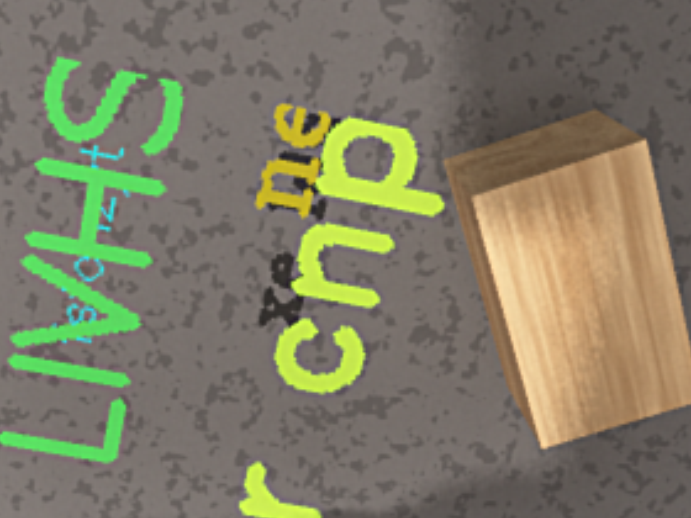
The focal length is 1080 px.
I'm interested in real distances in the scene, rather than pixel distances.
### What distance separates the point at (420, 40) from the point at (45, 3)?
62 mm

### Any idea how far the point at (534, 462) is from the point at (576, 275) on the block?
52 mm

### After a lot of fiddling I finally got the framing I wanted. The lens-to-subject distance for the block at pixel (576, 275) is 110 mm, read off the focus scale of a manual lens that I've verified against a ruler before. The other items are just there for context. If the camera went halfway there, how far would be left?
55 mm

